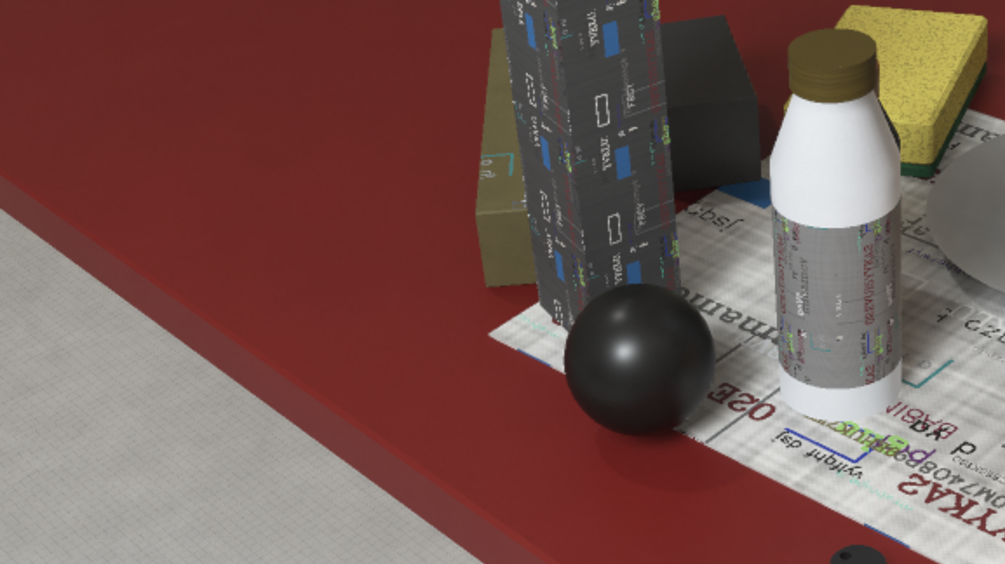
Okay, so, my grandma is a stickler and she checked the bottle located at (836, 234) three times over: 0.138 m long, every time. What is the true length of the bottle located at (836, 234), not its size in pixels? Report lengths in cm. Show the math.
Real size = 13.8 cm (as stated)
No estimate is needed, so the answer is 13.8 cm.
